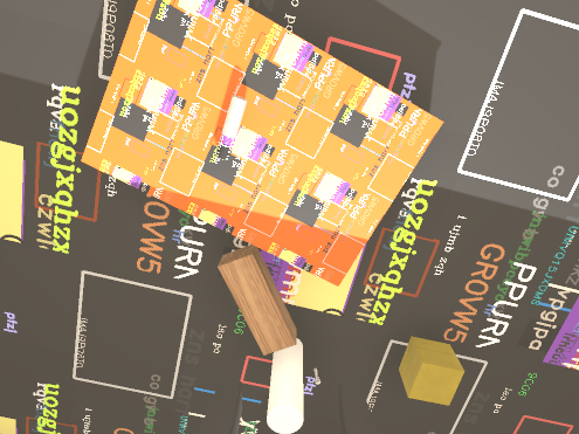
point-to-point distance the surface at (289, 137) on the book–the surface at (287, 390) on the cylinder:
0.193 metres.
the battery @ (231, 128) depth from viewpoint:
0.29 metres.
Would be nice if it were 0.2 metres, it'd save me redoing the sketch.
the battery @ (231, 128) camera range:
0.29 metres.
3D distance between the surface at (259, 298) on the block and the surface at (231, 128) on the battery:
0.144 metres.
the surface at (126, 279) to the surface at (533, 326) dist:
0.377 metres.
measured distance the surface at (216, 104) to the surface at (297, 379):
0.223 metres.
